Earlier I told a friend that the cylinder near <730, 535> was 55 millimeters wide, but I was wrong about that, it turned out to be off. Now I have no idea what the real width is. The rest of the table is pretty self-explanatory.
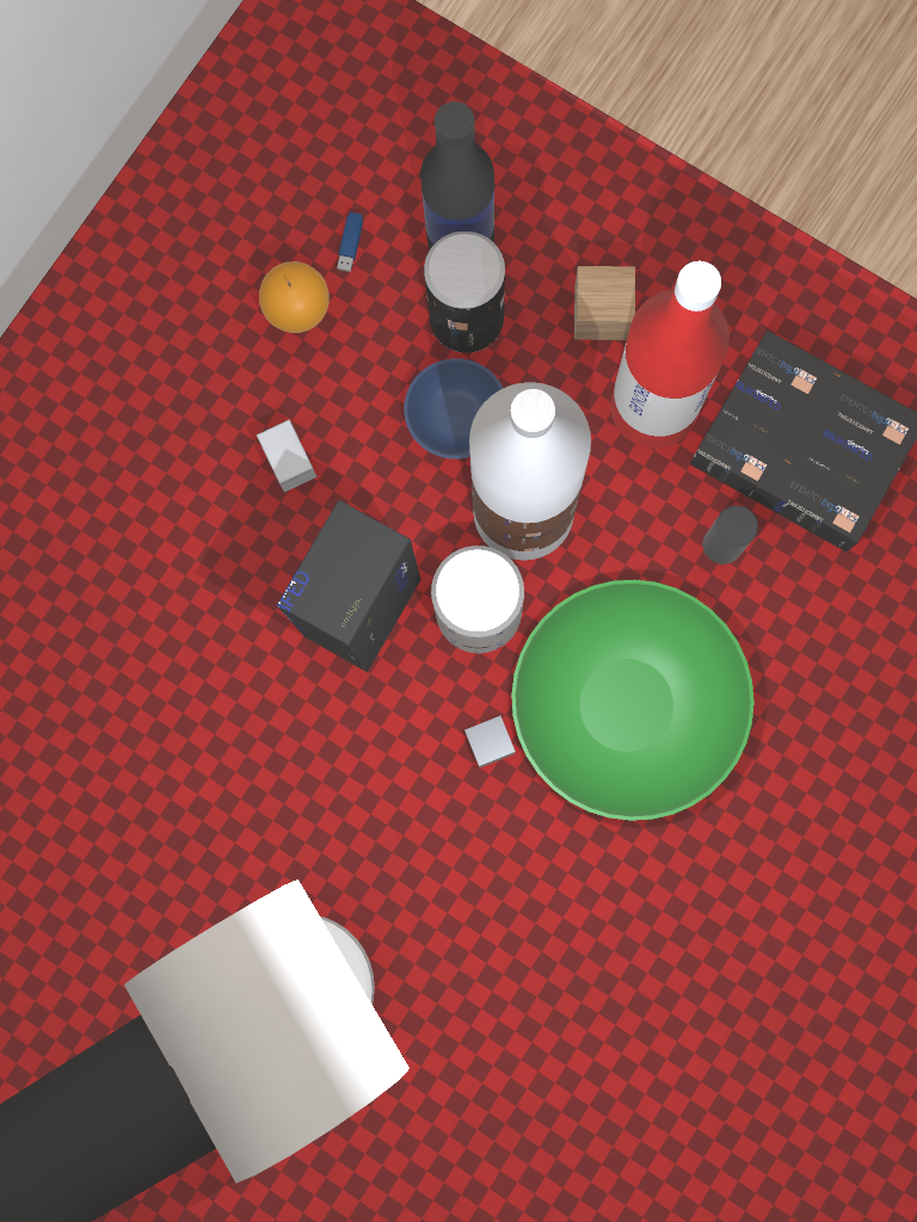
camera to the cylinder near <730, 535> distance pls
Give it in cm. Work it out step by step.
Actual size ≈ 3.3 cm
Edge pixels: (714, 522), (745, 548)
Apparent size = sqrt((745 - 714)^2 + (548 - 522)^2) = 40 px
Focal length ≈ 1530 px
Depth = focal length * actual size / apparent size = 1530 * 3.3 / 40 = 126.2 cm
